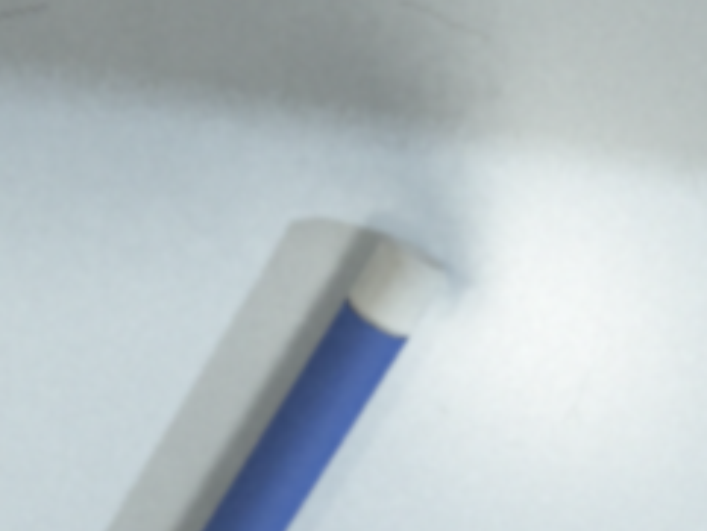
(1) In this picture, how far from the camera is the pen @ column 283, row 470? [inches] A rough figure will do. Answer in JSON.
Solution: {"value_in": 7}
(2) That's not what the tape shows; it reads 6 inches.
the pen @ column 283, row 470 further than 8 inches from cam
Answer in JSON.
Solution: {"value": false}
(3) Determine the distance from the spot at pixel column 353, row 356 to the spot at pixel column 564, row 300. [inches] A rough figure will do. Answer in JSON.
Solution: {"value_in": 1}
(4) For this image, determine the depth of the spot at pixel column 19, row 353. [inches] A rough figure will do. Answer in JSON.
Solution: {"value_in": 6}
